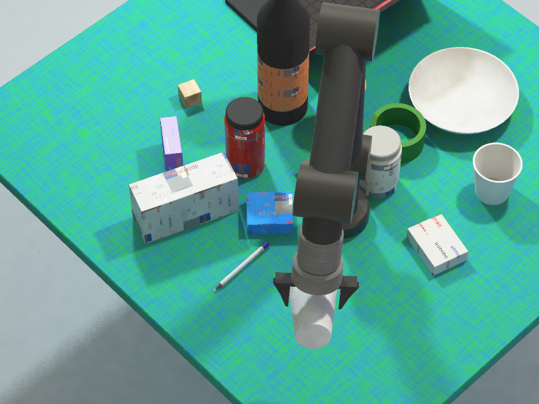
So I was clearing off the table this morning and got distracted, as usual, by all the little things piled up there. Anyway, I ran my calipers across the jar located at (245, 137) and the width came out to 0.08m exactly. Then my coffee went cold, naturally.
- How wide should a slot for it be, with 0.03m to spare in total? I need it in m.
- 0.11m
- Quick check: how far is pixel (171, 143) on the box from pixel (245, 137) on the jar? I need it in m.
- 0.17m
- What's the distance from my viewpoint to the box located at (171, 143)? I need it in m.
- 3.34m
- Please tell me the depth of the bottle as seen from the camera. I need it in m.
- 3.29m
